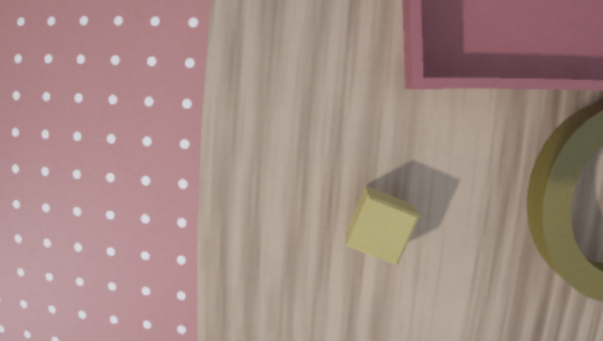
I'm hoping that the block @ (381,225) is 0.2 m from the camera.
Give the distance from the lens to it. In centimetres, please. 24.8
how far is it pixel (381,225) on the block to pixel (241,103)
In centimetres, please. 9.2
